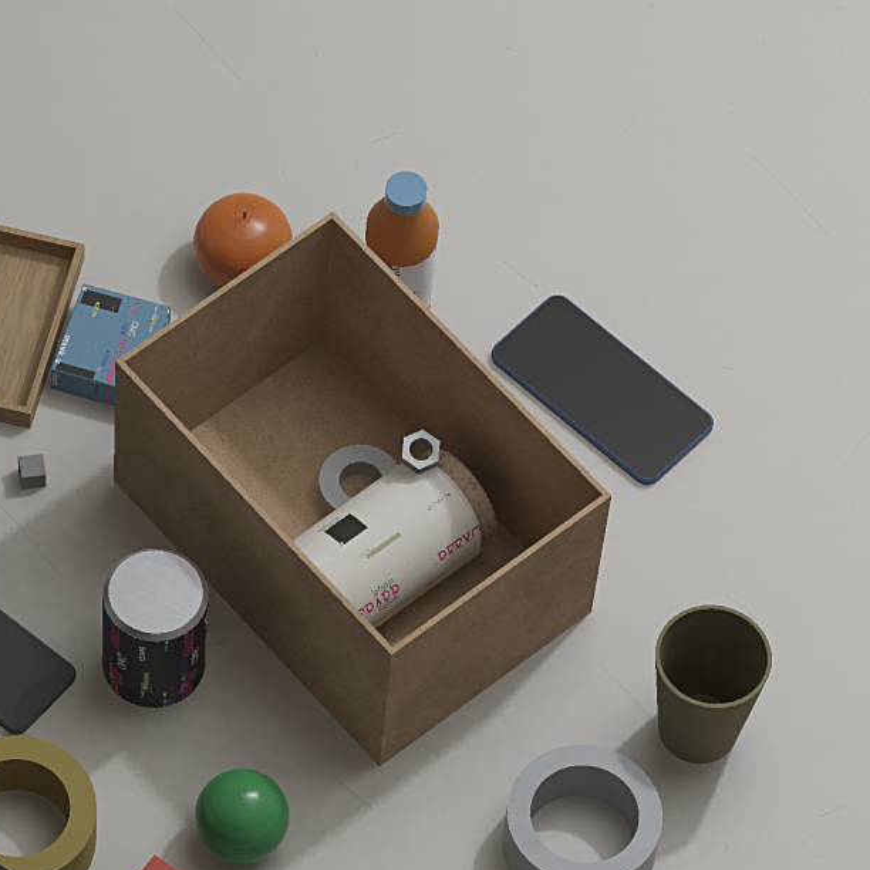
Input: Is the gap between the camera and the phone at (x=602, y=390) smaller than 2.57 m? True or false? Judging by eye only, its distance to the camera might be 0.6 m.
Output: False.
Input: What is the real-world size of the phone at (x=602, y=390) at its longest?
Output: Roughly 0.16 m.
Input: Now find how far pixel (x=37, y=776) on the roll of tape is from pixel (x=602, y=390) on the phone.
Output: Roughly 0.53 m.
